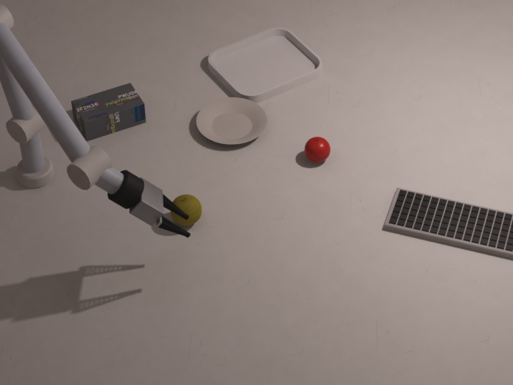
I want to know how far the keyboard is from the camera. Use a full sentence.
The range from the camera to the keyboard is 2.75 m.
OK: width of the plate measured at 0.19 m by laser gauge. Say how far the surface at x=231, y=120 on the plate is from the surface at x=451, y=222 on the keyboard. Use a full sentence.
Taking depth into account, the surface at x=231, y=120 on the plate and the surface at x=451, y=222 on the keyboard are 0.67 m apart.
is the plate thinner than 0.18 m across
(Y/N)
N.
